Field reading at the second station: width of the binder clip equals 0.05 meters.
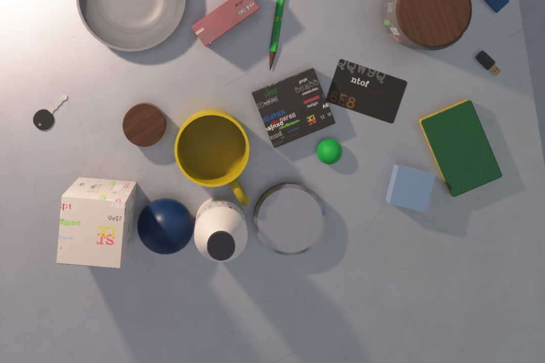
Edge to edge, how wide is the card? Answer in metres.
0.05
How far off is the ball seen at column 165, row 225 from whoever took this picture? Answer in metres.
1.91
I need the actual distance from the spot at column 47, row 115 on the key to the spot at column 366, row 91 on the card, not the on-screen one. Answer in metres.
0.38
